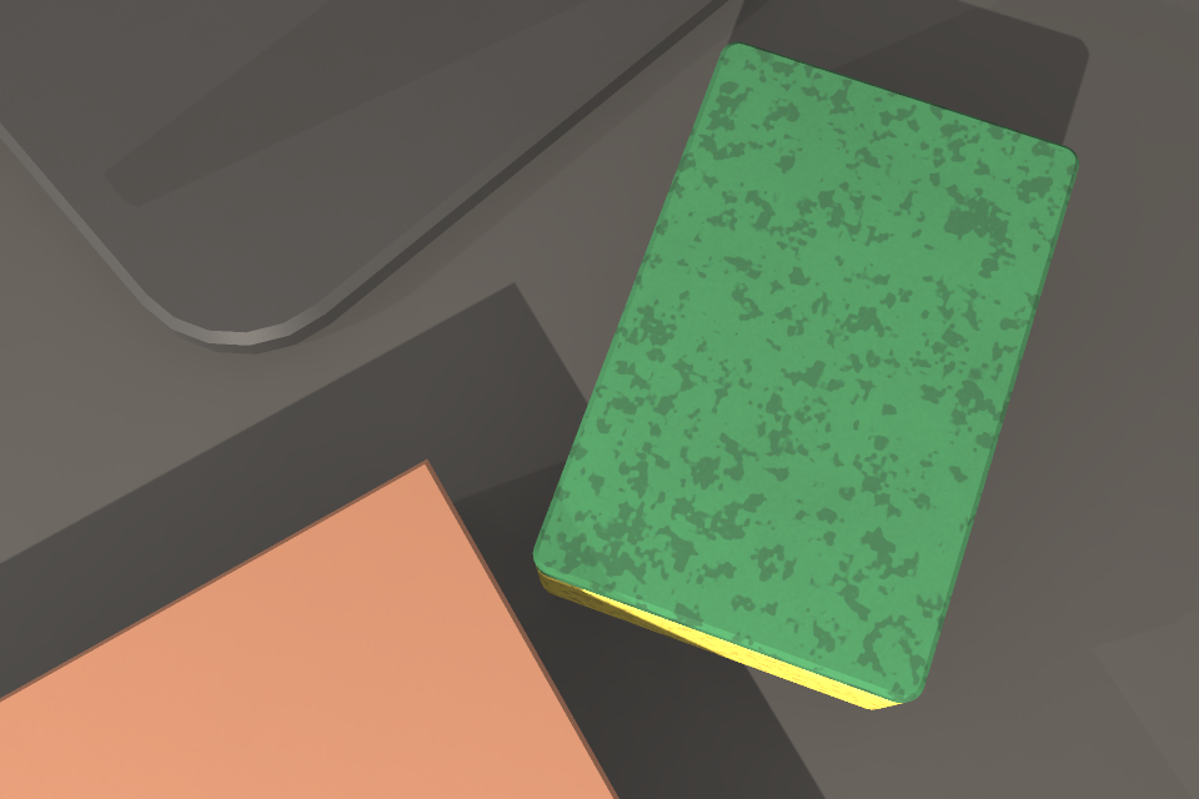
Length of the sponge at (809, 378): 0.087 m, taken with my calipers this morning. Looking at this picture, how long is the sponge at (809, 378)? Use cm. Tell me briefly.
8.7 centimetres end to end.
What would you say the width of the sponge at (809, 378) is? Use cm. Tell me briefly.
5.5 centimetres wide.
